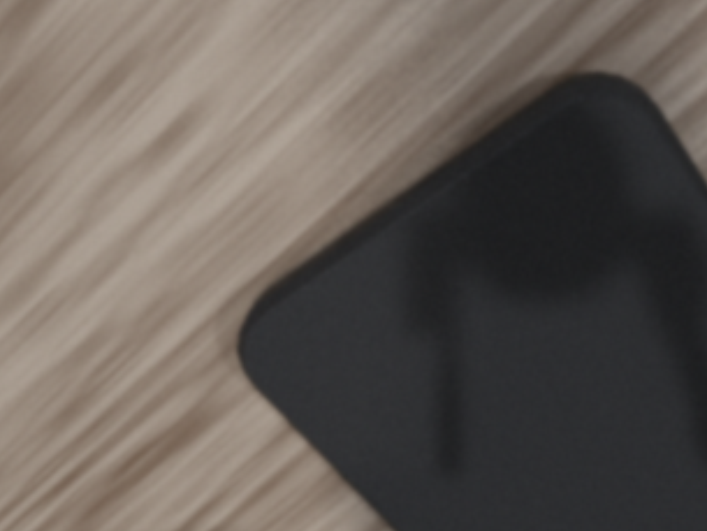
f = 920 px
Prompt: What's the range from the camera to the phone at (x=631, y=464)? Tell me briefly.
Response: Depth: 5.5 in.

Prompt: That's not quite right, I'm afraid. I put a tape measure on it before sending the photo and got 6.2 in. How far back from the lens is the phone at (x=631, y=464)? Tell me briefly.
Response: Depth: 6.2 in.

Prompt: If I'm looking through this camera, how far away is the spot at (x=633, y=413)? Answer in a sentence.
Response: The depth is 6 in.

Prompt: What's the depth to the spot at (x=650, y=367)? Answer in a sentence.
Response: The camera is 5.9 in from the spot at (x=650, y=367).

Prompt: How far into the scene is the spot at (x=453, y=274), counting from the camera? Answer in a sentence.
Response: That's 5.9 in.

